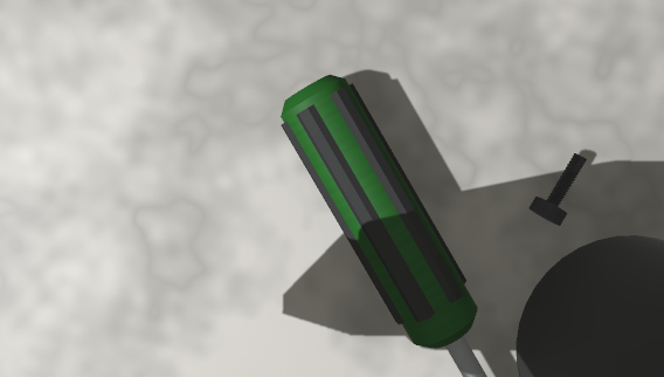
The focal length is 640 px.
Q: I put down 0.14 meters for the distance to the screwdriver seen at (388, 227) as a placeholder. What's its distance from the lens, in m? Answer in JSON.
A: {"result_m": 0.16}
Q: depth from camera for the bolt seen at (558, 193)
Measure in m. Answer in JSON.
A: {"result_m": 0.18}
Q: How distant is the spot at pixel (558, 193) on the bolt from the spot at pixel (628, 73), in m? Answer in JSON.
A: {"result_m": 0.04}
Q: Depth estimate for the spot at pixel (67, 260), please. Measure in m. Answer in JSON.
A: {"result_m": 0.18}
